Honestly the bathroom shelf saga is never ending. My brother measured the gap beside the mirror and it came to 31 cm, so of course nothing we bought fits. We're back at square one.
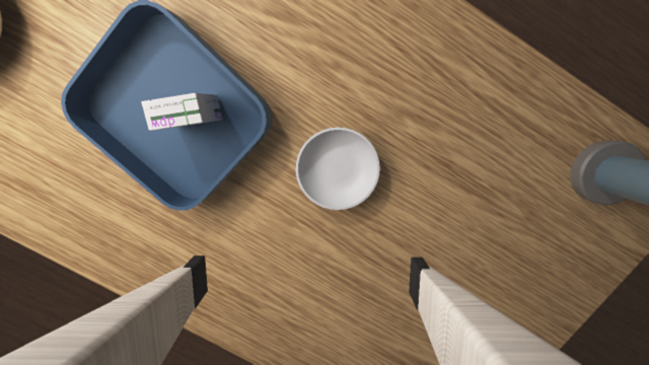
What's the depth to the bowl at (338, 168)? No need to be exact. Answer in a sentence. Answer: The depth is 47 cm.
